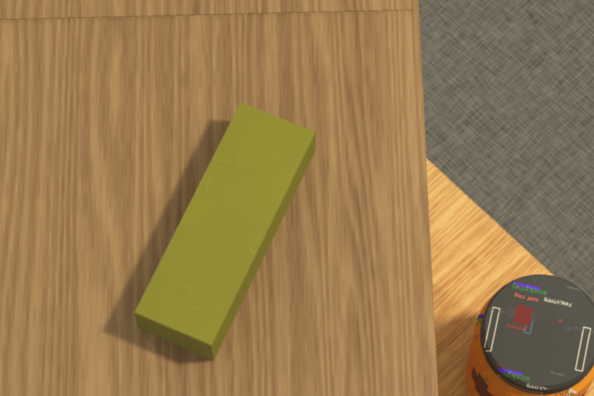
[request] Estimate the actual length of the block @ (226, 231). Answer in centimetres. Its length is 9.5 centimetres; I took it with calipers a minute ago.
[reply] 9.5
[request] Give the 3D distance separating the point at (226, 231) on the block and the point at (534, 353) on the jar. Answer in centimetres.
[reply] 26.9
